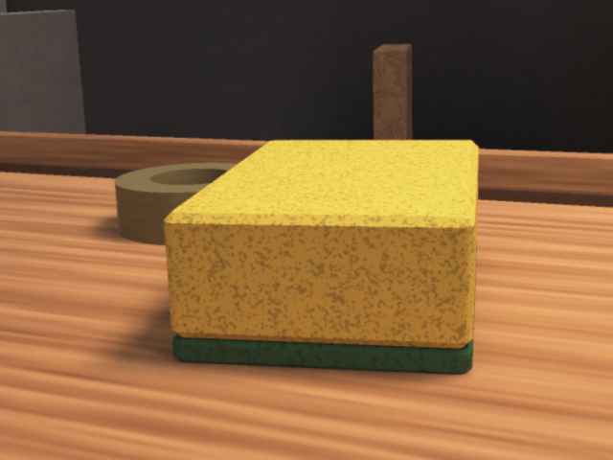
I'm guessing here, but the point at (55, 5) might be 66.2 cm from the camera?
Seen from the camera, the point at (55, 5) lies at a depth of 408.8 cm.
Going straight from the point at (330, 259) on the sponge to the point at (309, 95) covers 346.6 cm.
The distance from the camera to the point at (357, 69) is 351.6 cm.
